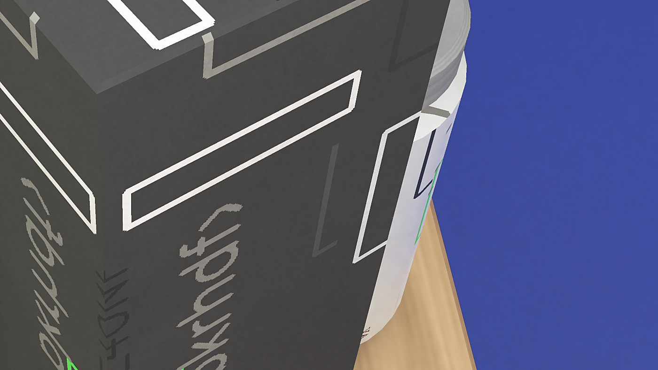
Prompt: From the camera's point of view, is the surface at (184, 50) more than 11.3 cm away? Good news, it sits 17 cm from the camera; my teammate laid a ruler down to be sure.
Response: yep

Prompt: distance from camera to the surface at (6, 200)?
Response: 22.2 cm

